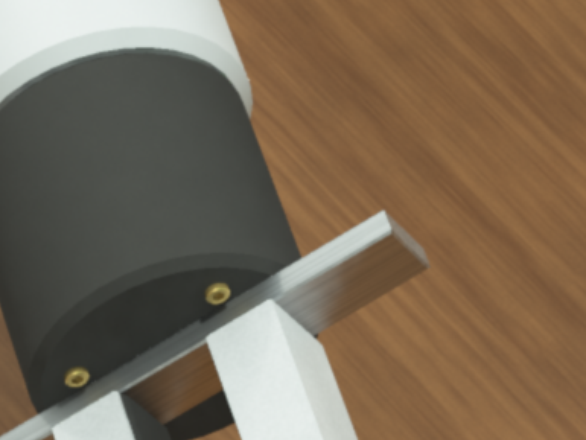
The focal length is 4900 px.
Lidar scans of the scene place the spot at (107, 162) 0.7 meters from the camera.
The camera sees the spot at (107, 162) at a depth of 0.7 meters.
